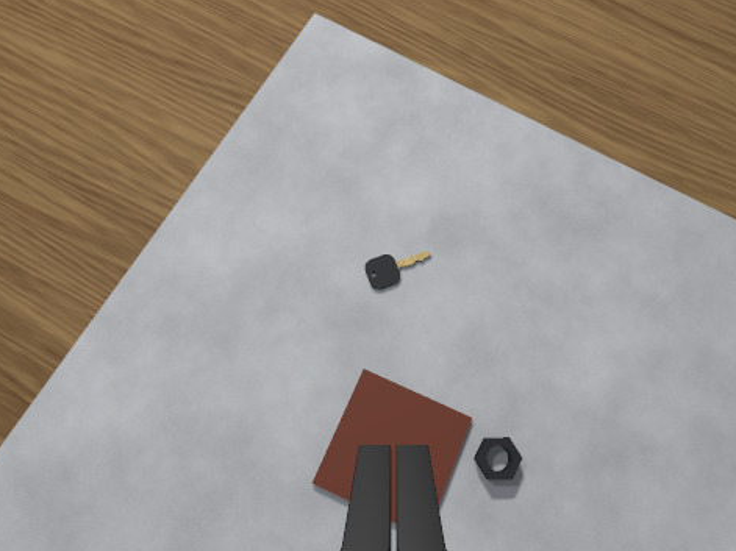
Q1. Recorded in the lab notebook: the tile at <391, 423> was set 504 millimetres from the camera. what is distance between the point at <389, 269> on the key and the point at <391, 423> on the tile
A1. 131 millimetres

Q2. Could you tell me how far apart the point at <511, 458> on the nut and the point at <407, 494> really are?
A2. 376 millimetres

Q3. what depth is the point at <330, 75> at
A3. 595 millimetres

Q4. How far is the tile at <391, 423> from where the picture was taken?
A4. 504 millimetres

